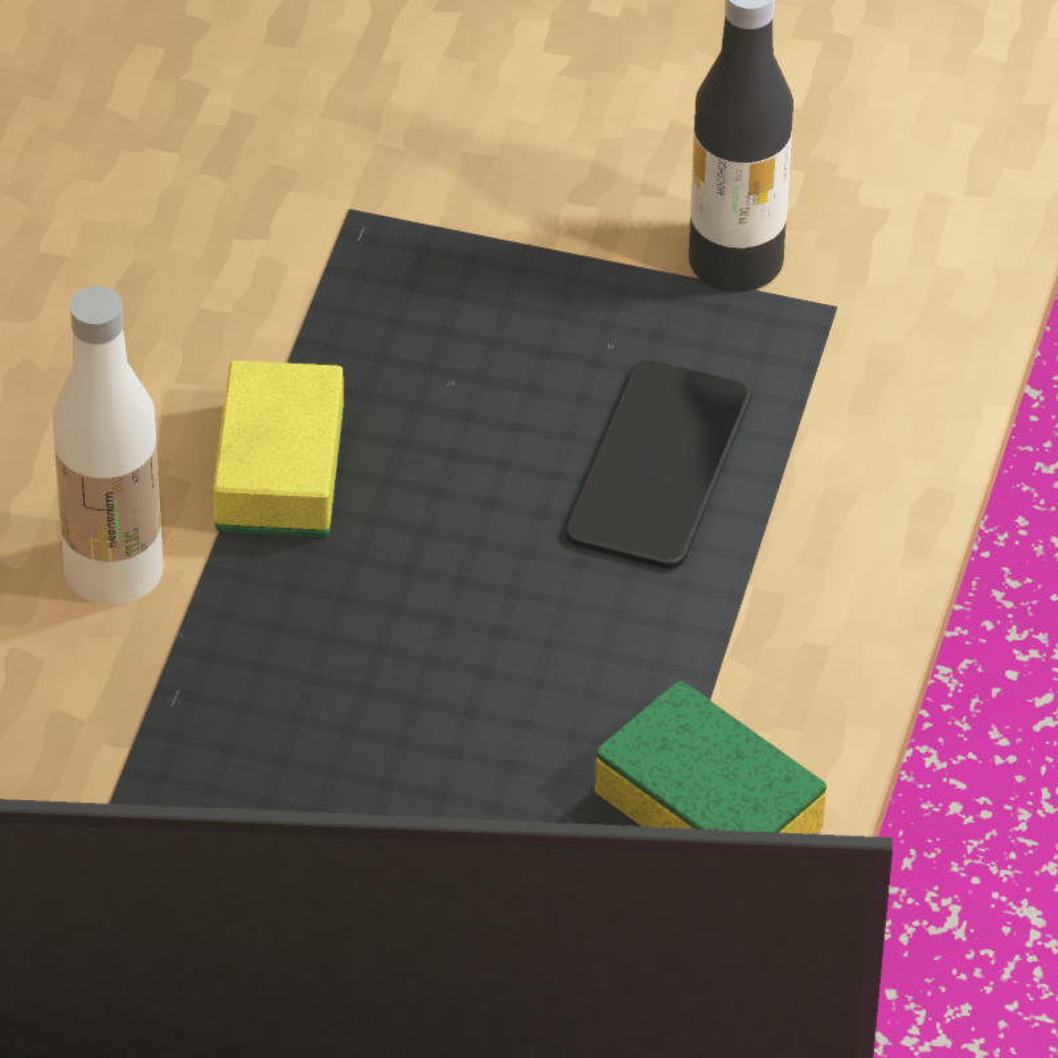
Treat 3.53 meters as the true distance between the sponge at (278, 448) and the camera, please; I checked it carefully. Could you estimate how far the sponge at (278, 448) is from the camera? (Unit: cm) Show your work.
Distance ≈ 353.0 cm (from the question)
No estimate is needed, so the answer is 353.0 cm.
